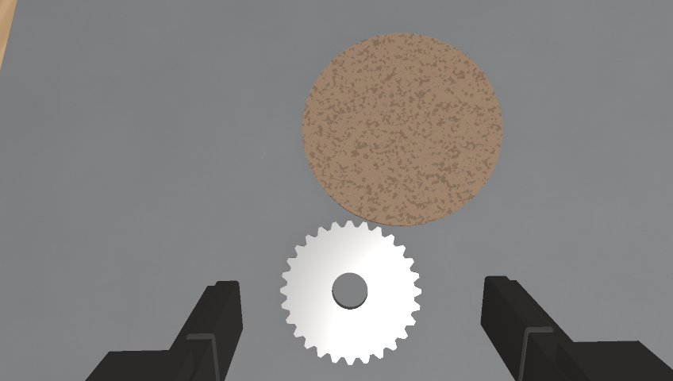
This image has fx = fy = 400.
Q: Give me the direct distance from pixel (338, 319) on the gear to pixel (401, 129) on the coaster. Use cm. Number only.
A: 8.6
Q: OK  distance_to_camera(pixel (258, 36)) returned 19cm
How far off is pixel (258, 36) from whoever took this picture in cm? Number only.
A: 19
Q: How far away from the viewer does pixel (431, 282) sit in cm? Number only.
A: 17
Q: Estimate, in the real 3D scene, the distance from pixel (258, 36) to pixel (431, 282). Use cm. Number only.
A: 13.8
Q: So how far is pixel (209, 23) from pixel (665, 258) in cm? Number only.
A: 22.7
